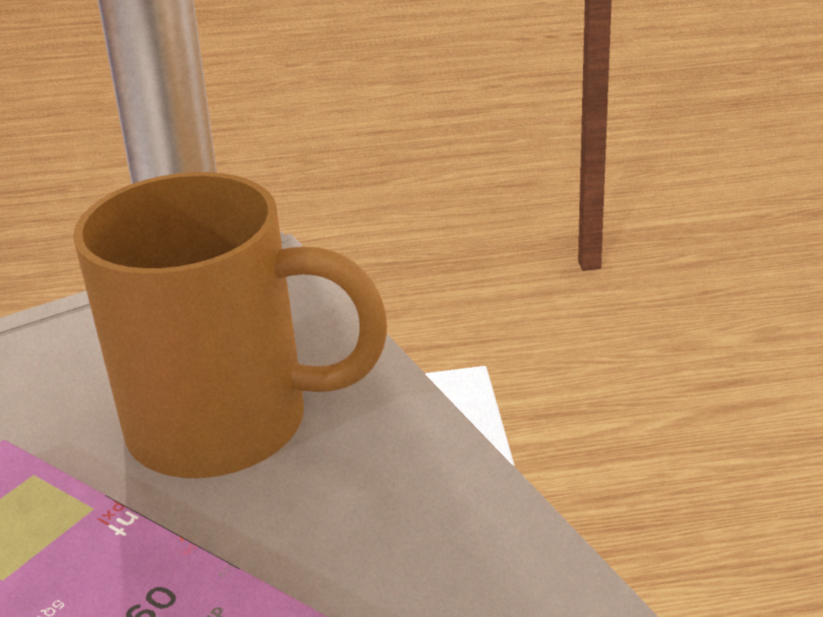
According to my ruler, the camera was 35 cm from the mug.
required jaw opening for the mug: 9 cm
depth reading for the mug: 35 cm
